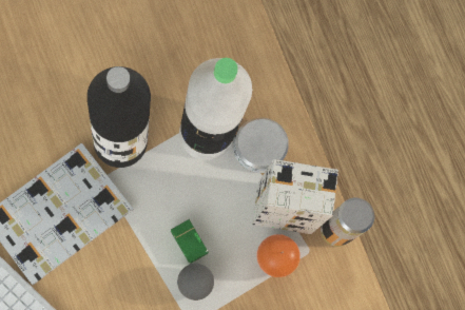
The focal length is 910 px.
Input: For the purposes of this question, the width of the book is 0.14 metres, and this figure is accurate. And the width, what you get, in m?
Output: 0.14 metres
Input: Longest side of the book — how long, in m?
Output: 0.2 metres
